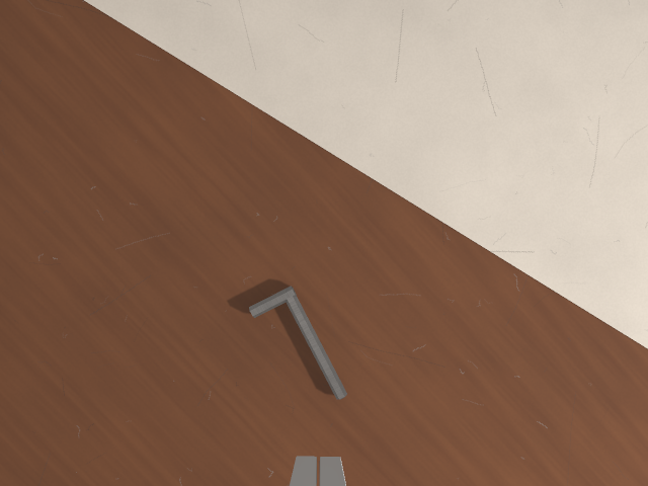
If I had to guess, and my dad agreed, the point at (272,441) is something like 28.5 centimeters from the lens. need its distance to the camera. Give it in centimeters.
24.6
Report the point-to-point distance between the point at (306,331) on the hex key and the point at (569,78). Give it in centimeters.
13.6
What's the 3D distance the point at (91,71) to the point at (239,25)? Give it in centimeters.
5.7
